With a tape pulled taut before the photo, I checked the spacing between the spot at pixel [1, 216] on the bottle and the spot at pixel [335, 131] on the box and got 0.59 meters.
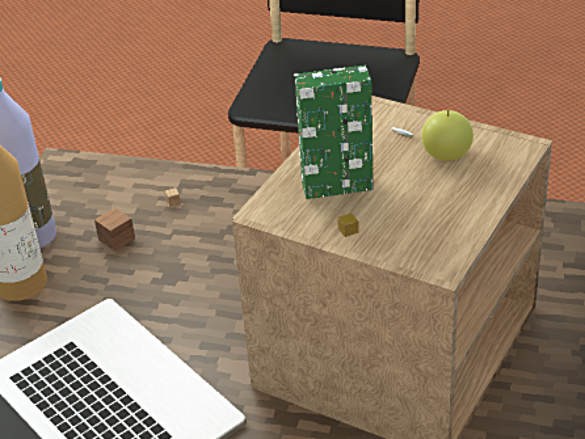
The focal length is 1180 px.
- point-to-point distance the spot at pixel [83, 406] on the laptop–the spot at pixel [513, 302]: 0.67 meters
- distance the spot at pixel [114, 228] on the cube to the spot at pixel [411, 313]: 0.68 meters
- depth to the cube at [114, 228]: 1.96 meters
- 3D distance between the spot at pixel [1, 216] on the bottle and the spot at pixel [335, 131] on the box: 0.59 meters
